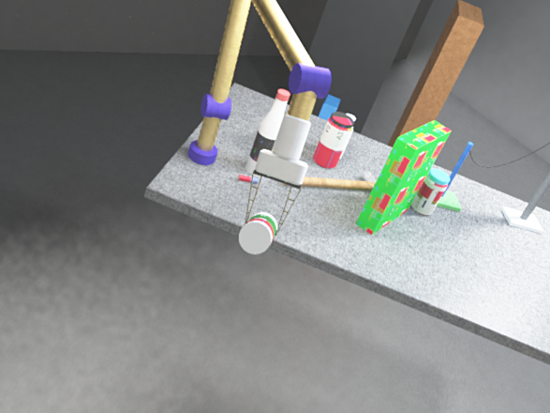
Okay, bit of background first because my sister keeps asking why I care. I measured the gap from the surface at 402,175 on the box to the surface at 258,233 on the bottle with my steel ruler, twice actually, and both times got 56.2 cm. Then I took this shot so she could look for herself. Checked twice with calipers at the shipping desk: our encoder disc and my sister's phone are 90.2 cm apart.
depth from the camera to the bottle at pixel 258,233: 123.7 cm
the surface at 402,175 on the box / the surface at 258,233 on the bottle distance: 56.2 cm
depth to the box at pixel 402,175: 164.4 cm
